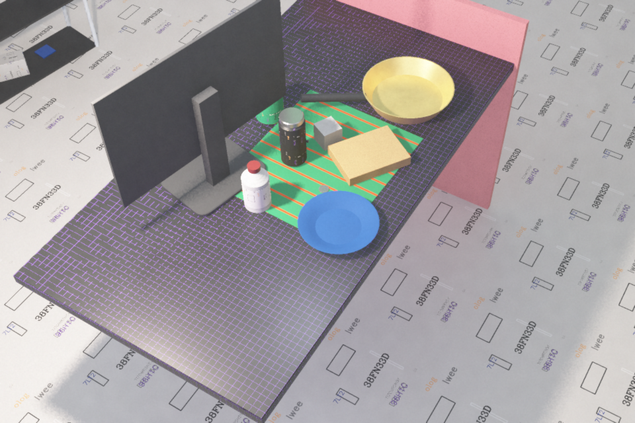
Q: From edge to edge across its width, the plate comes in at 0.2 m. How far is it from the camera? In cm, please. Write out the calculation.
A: Actual size ≈ 20.0 cm (given)
Edges: (297, 222), (379, 222)
Size in the image = 379 - 297 = 82 px
Focal length ≈ 840 px
Depth = focal length × actual size / size in the image = 840 × 20.0 / 82 = 204.9 cm
